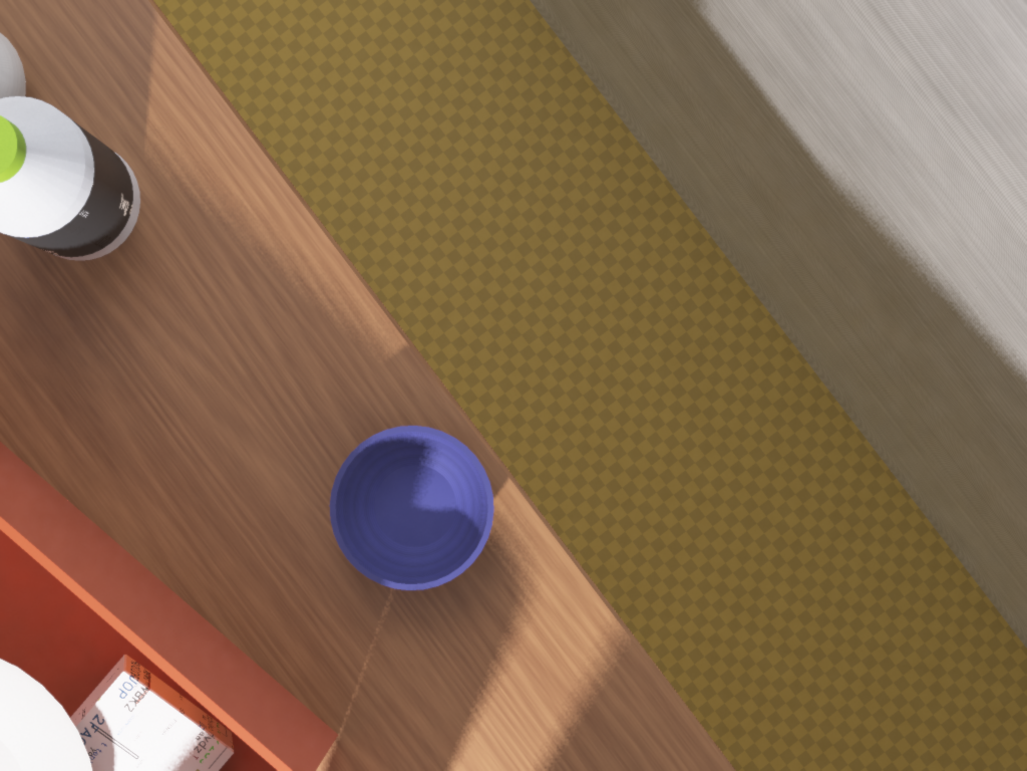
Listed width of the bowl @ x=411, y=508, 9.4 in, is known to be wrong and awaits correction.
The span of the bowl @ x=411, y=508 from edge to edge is 3.2 in.
